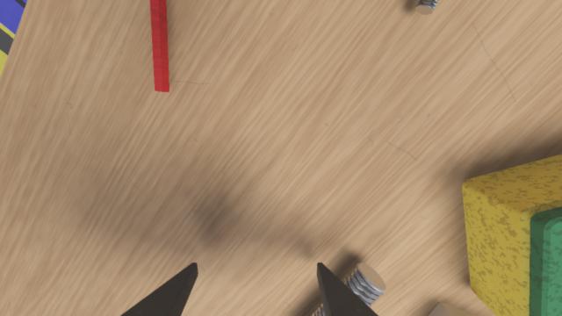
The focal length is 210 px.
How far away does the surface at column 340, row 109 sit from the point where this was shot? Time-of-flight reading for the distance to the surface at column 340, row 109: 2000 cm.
About 9.4 cm, going by the photo. Is 2000 cm a typo?
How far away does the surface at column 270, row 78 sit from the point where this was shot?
I'd estimate 9.1 cm.
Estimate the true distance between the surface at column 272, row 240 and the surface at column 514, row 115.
About 12.5 cm.
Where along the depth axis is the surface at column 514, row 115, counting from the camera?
Around 9.4 cm.
